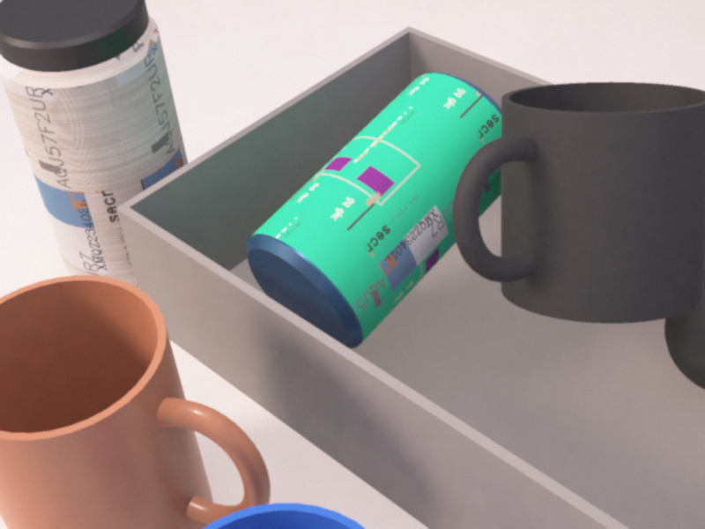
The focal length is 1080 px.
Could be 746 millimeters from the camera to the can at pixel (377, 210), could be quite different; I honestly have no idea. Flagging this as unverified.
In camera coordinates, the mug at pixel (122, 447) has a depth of 372 millimeters.
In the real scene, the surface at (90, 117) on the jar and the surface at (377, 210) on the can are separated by 139 millimeters, point to point.
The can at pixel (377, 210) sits 450 millimeters from the camera.
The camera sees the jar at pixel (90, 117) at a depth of 485 millimeters.
